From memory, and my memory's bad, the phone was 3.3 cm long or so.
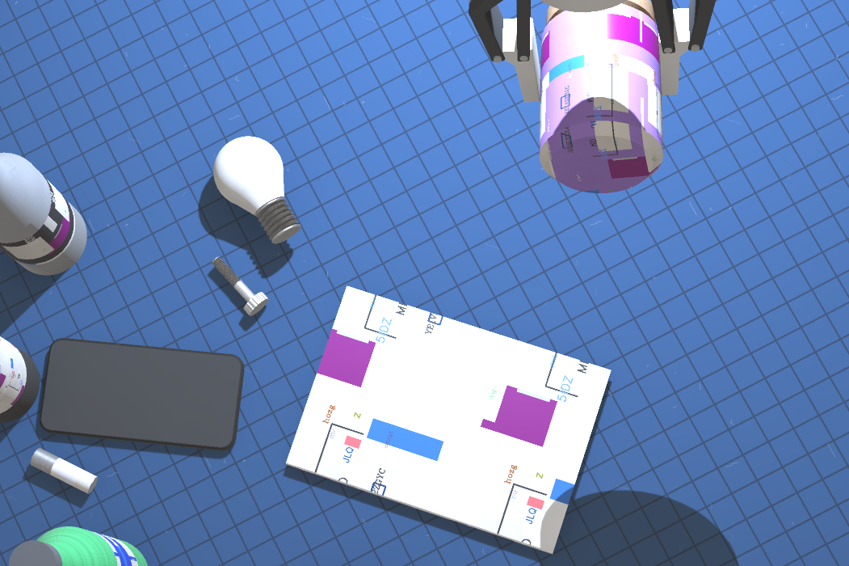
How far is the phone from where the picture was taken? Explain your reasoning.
Physical size ≈ 15.0 cm
Edges: (44, 383), (240, 403)
Size in pixels = √((240 - 44)² + (403 - 383)²) = 197 px
Focal length ≈ 1870 px
Distance from the camera = focal length · physical size / size in pixels = 1870 · 15.0 / 197 = 142.4 cm
